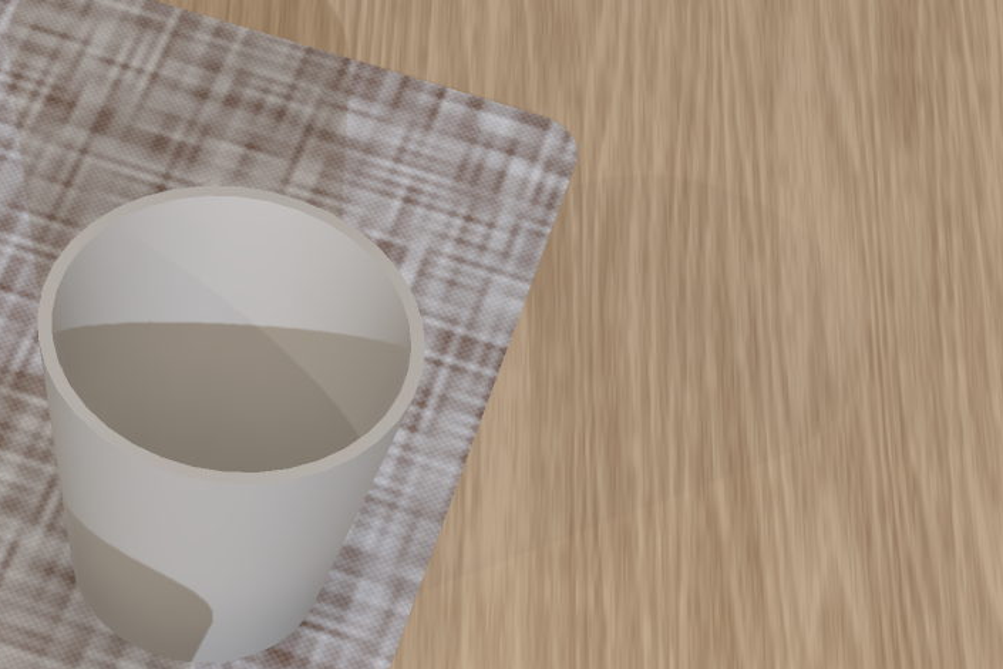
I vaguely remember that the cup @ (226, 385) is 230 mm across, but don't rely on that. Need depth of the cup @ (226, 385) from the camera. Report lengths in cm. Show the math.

Actual size ≈ 7.7 cm
Edge pixels: (39, 336), (366, 493)
Size in pixels = √((366 − 39)² + (493 − 336)²) = 363 px
Focal length ≈ 3580 px
Depth = focal length × actual size / size in pixels = 3580 × 7.7 / 363 = 75.9 cm
